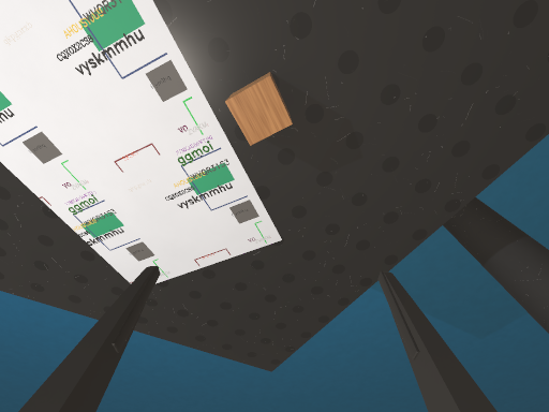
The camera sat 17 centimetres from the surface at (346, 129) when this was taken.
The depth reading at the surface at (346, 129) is 17 centimetres.
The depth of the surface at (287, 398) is 169.5 centimetres.
